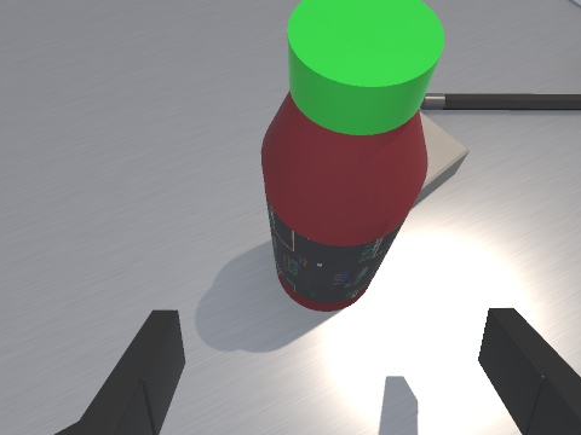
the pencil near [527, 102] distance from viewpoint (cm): 22
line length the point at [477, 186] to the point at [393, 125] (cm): 15
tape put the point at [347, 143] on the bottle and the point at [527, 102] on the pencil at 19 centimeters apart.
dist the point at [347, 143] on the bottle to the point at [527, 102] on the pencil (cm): 19
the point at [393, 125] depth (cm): 8
